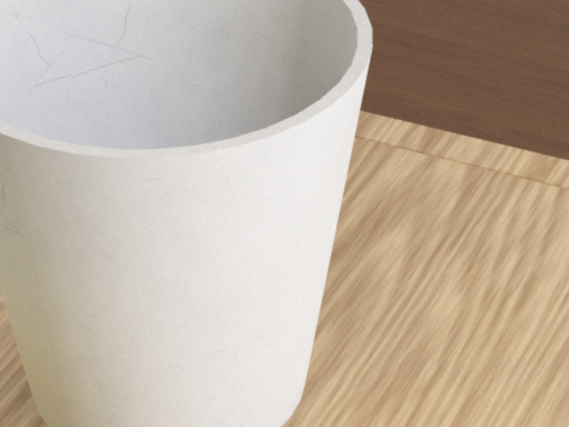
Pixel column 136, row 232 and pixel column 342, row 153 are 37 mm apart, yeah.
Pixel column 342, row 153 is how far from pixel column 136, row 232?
37 mm

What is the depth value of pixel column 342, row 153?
About 318 mm

